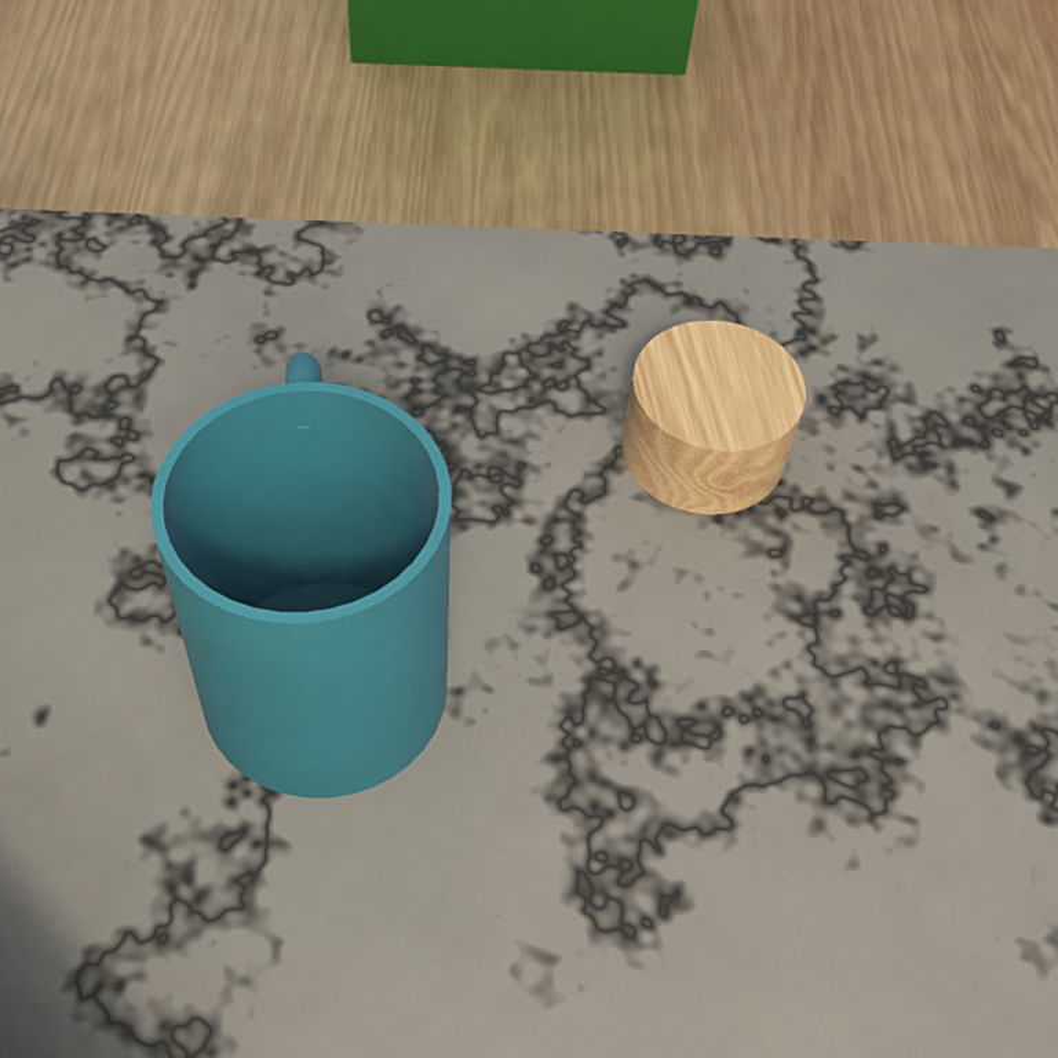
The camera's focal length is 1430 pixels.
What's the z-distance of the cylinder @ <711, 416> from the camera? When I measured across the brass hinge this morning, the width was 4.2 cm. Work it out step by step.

Physical span ≈ 5.4 cm
Endpoints: (629, 390), (791, 444)
Span in the image = √((791 - 629)² + (444 - 390)²) = 171 px
Distance = focal length · physical span / span in the image = 1430 · 5.4 / 171 = 45.2 cm
